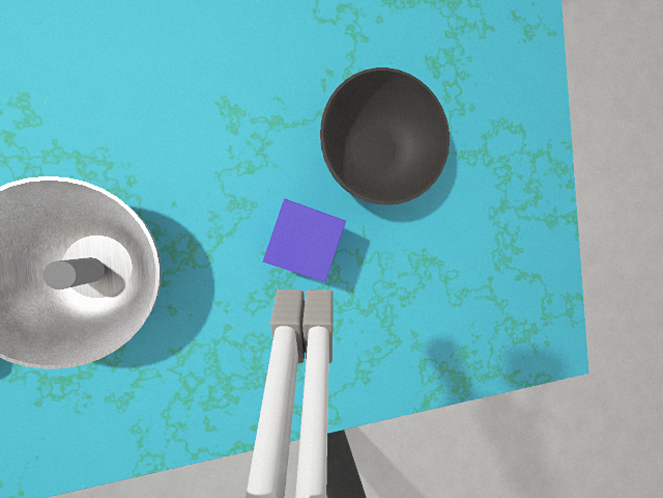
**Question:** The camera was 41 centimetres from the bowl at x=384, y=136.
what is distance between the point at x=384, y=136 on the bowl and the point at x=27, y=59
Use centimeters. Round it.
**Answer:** Straight line: 43 centimetres.

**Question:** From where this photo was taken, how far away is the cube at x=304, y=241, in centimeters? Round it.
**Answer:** The depth is 33 centimetres.

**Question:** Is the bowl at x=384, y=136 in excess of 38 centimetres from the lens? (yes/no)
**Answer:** yes

